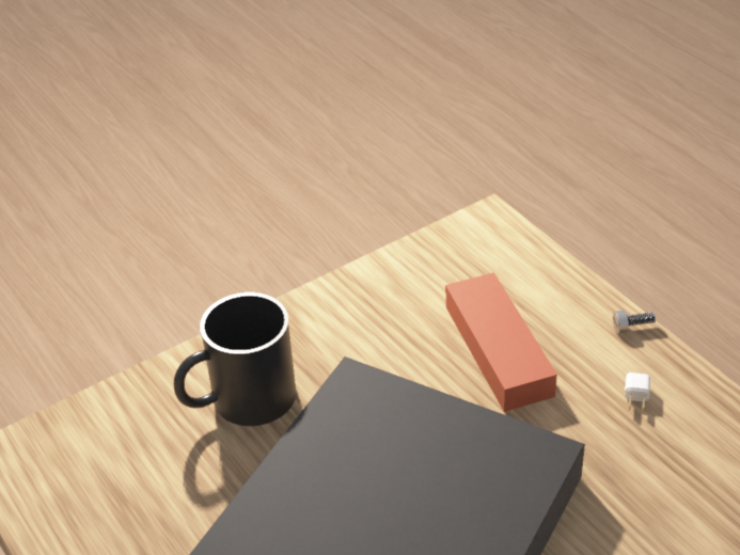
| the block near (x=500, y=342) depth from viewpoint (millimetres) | 1206 |
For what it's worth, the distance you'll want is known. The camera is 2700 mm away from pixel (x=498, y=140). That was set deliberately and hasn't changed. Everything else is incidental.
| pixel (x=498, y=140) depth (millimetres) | 2700 |
